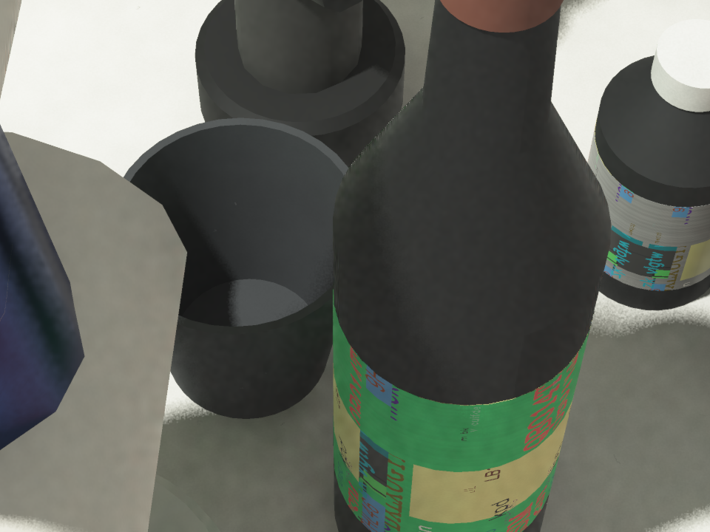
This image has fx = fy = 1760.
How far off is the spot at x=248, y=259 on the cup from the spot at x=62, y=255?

Close to 25.2 cm.

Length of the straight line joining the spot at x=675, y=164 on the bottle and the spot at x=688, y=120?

Around 1.7 cm.

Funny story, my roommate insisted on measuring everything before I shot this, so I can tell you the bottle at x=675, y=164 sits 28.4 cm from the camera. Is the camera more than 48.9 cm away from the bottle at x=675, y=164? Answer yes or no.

No.

